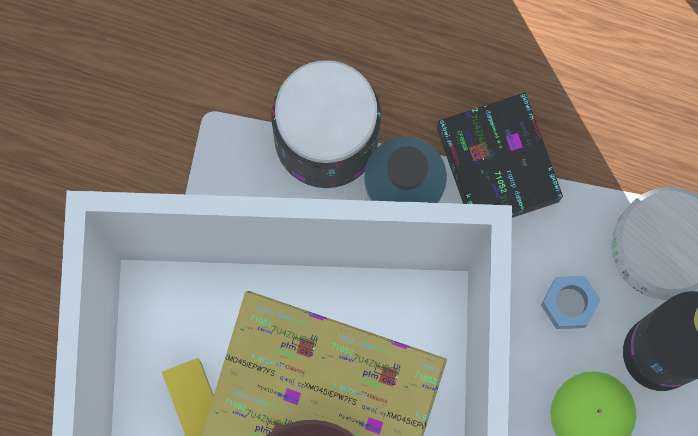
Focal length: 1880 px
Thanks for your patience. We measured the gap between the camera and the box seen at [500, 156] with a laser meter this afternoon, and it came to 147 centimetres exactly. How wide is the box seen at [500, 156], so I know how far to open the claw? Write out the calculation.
Depth ~ 147.0 cm (your figure)
Edge pixels: (453, 177), (544, 145)
Size in pixels = sqrt((544 - 453)**2 + (177 - 145)**2) = 96 px
Physical size = depth * size in pixels / focal length = 147.0 * 96 / 1880 = 7.5 cm
